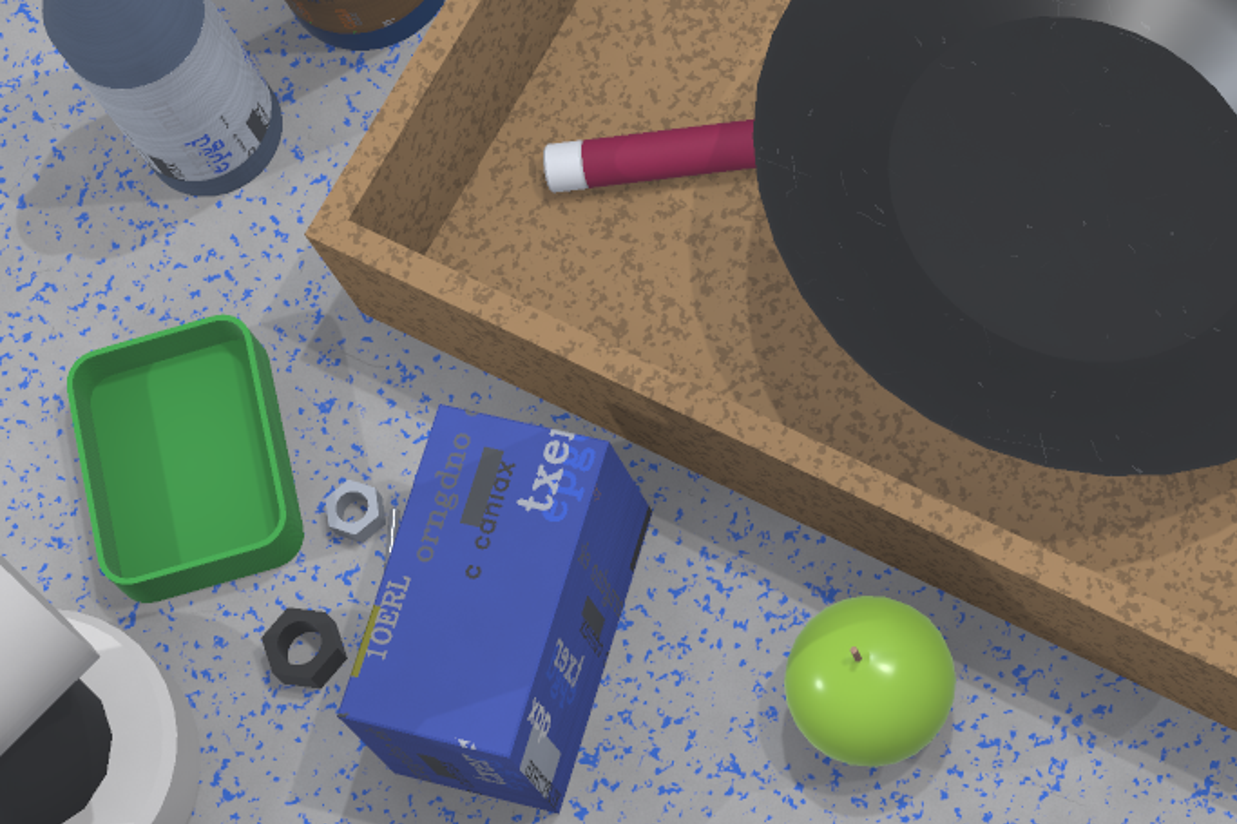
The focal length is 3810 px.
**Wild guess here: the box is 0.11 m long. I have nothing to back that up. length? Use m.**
0.13

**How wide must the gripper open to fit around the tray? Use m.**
0.08

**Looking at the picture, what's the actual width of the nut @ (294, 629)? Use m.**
0.03

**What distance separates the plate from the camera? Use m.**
1.38

